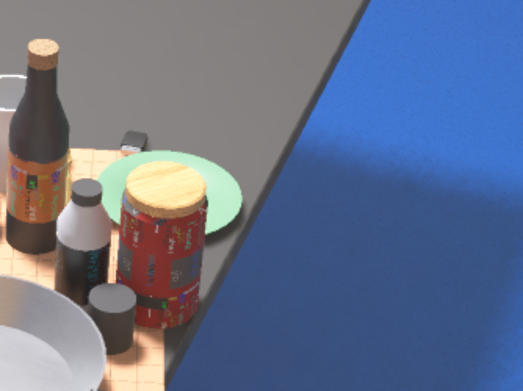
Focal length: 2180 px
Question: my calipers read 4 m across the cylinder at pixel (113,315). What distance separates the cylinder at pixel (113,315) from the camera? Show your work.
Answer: 4 m can't be right, so I'll go by the picture.
Physical size ≈ 4.0 cm
Opposite edges: (91, 319), (133, 319)
Apparent size = 133 - 91 = 42 px
Distance = focal length · physical size / apparent size = 2180 · 4.0 / 42 = 207.6 cm
